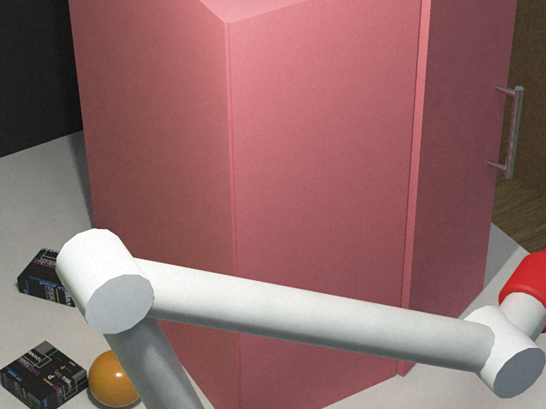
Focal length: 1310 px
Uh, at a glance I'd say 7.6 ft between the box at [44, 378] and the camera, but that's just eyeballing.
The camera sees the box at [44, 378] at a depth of 5.5 ft.
